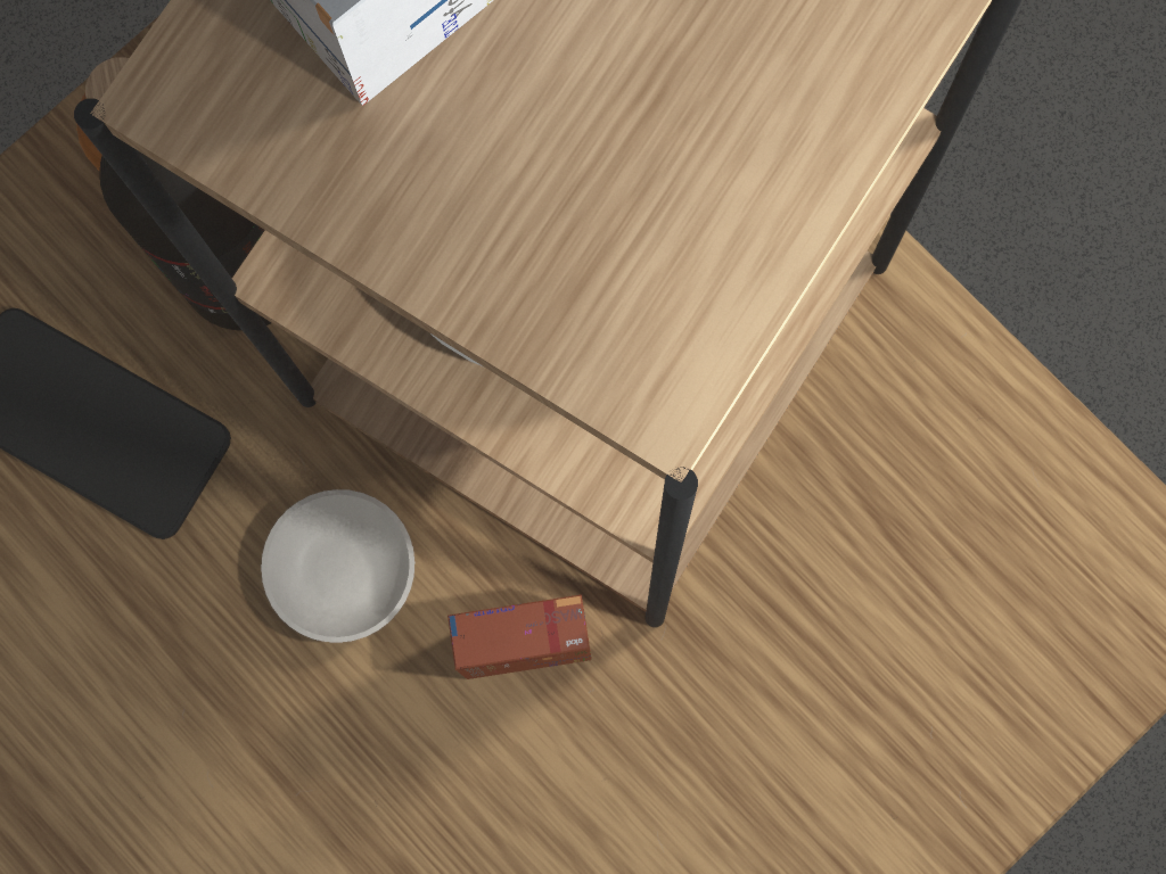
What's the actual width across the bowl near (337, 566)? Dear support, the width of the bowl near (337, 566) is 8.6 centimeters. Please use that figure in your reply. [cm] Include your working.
Physical span: about 8.6 cm (your figure)
No estimate is needed, so the answer is 8.6 cm.
